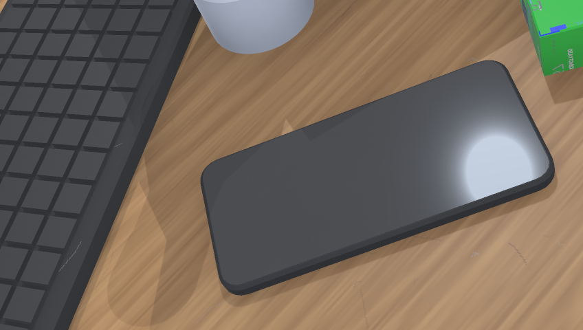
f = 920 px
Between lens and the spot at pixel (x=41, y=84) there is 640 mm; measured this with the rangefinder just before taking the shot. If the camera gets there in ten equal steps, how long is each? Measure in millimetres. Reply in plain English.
Going by the figure you gave, it's 64 mm.
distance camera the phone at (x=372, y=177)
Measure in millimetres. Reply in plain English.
The phone at (x=372, y=177) is at a depth of 527 mm.
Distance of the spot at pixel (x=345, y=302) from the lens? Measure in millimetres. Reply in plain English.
The spot at pixel (x=345, y=302) sits 500 mm from the camera.
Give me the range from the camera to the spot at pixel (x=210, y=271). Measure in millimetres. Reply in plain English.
The camera depth at the spot at pixel (x=210, y=271) is 537 mm.
